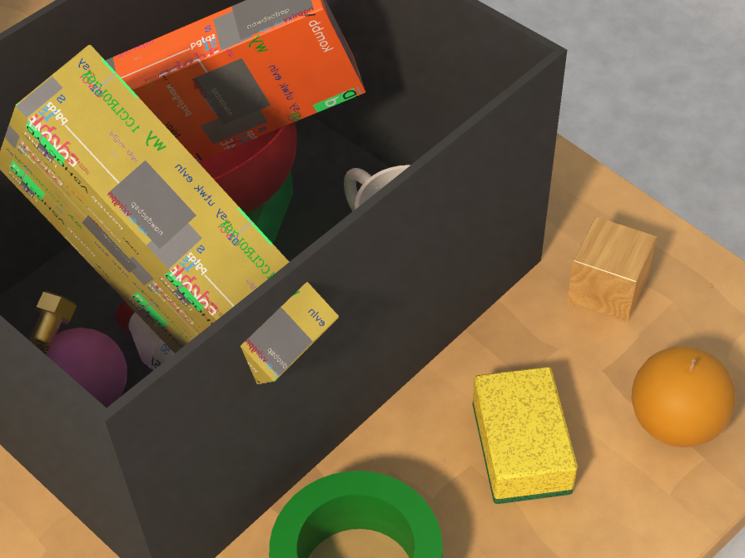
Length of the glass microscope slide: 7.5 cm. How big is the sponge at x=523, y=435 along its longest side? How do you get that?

Distance from the camera: about 90.3 cm
Edges: (511, 371), (538, 498)
Size in pixels = sqrt((538 - 511)^2 + (498 - 371)^2) = 130 px
Focal length: about 1280 px
Real size = distance from the camera * size in pixels / focal length = 90.3 * 130 / 1280 = 9.2 cm
